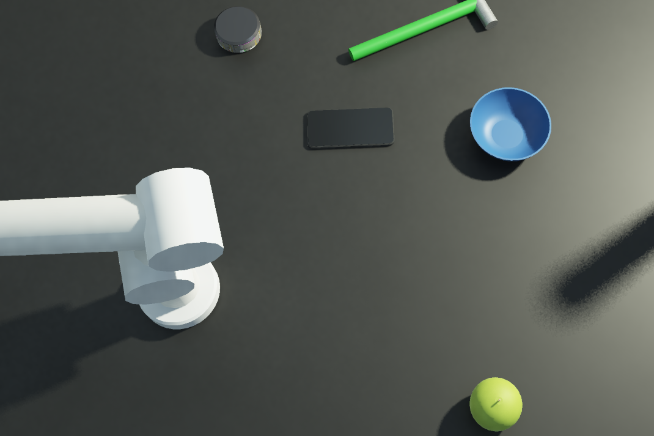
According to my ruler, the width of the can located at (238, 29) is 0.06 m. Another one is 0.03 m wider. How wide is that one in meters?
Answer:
That would be 0.09 m.
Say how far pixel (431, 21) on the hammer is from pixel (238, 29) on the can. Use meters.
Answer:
Straight line: 0.26 m.
